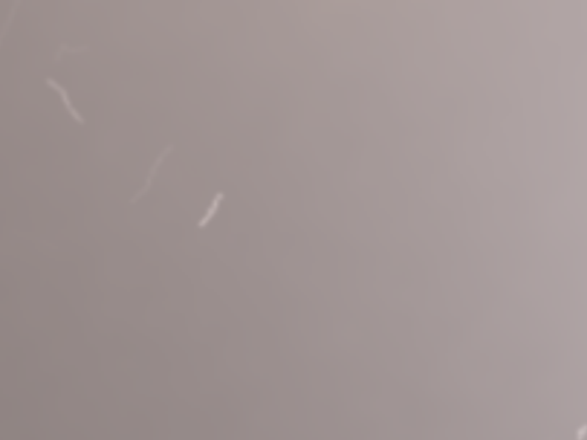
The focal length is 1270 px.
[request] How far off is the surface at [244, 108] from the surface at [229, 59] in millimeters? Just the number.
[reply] 10
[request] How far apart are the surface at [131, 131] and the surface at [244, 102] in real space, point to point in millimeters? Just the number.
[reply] 21
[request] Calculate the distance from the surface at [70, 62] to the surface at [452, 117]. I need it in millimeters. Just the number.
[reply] 66
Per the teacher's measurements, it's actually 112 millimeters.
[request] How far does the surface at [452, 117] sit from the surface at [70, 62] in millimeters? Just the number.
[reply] 112
